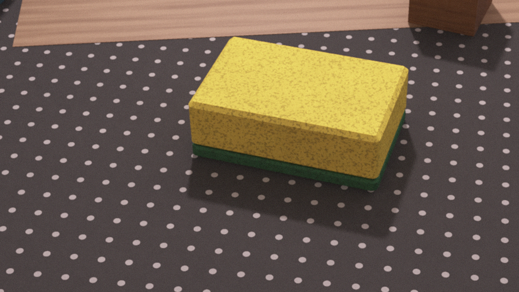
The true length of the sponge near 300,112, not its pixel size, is 9.2cm.
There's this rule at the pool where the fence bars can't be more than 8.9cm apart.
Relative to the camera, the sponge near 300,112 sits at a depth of 46.8cm.
